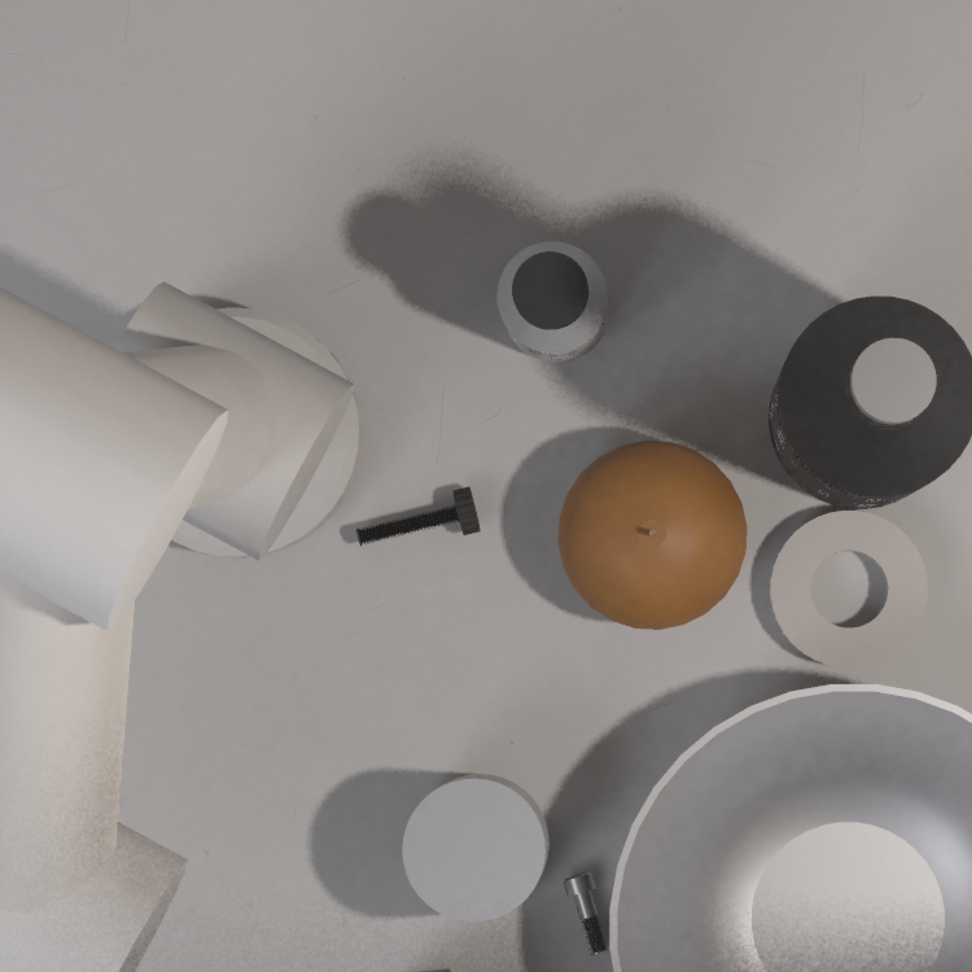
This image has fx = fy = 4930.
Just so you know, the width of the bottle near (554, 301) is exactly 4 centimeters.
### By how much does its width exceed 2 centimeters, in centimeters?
2

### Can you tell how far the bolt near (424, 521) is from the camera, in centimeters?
186

